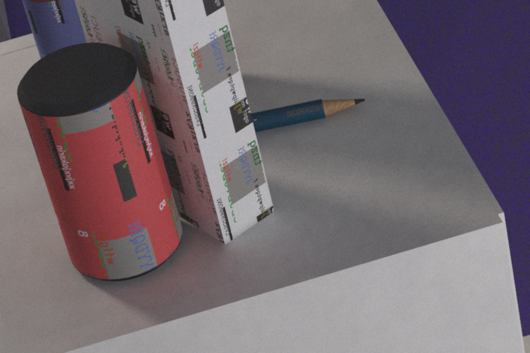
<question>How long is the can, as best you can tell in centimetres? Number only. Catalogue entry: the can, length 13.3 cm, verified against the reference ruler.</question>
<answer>13.3</answer>
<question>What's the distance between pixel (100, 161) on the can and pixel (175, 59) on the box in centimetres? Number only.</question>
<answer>6.8</answer>
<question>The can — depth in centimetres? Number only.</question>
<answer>91.9</answer>
